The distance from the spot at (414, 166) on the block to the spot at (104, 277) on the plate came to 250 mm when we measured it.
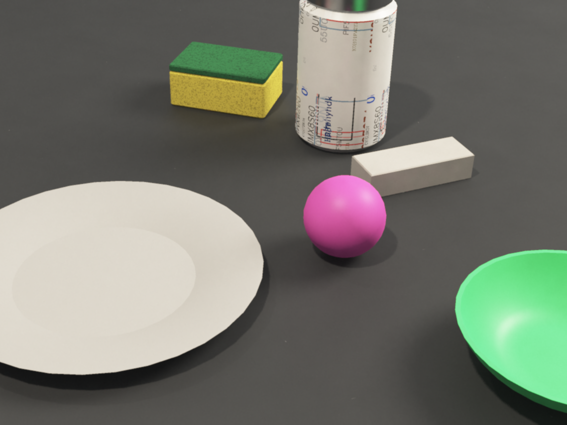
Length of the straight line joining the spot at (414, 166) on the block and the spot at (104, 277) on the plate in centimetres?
25 cm
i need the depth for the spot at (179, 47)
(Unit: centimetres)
92.8 cm
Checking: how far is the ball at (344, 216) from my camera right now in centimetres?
58.7 cm
